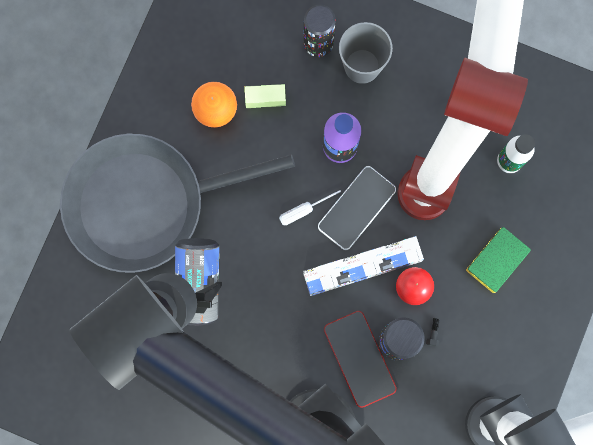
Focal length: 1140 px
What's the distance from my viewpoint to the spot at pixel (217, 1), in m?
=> 2.04
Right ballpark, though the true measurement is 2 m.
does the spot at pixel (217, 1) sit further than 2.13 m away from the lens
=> nope
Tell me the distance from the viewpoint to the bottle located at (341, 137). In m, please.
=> 1.82
